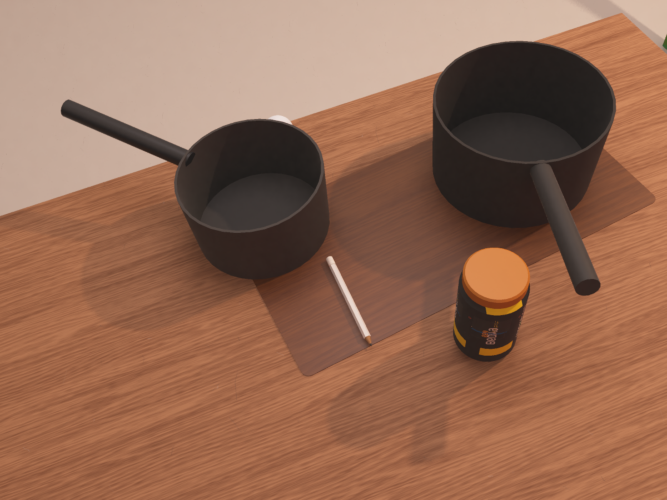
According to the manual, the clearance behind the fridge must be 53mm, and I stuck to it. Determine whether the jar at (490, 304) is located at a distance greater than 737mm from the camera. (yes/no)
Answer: No
